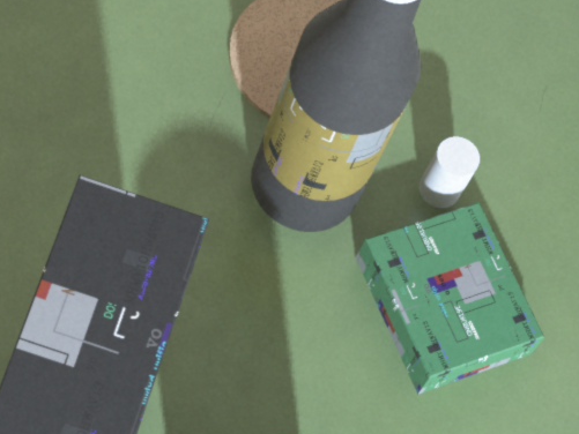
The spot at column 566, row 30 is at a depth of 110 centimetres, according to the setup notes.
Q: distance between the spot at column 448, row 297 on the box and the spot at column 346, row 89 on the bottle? ~14.8 centimetres
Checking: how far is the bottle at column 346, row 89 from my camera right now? ~89.3 centimetres
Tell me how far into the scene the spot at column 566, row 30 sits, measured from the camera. 110 centimetres
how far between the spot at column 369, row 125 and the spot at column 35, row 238 ~18.7 centimetres
